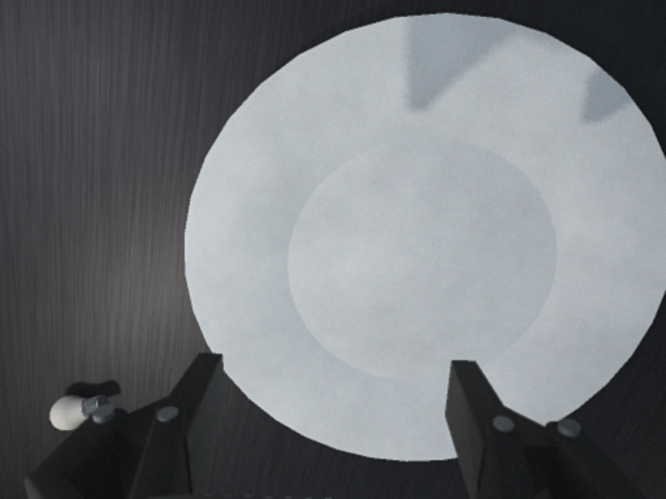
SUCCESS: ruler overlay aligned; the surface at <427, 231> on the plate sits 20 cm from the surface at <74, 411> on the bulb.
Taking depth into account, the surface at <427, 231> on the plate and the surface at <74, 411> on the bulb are 20 cm apart.
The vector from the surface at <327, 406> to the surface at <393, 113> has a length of 14.7 cm.
